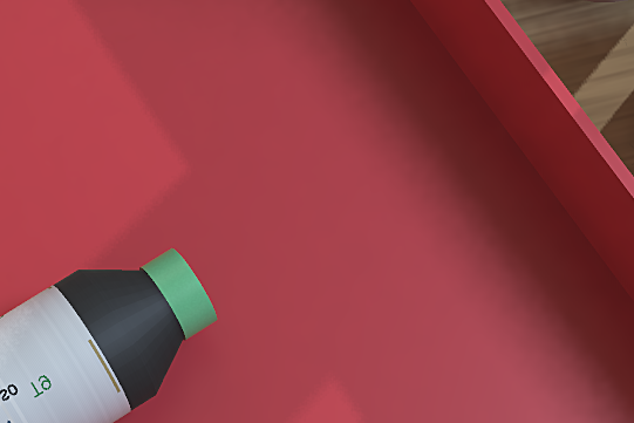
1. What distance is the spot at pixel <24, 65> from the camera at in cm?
Somewhere near 92.7 centimetres.
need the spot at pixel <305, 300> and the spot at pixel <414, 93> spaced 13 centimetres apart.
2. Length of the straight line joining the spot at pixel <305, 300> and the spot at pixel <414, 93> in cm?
9 centimetres
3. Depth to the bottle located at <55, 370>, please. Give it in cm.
83.6 centimetres, roughly.
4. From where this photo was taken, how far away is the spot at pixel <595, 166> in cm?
85.3 centimetres from the camera.
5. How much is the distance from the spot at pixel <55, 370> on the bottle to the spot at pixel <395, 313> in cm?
I get 13.2 centimetres.
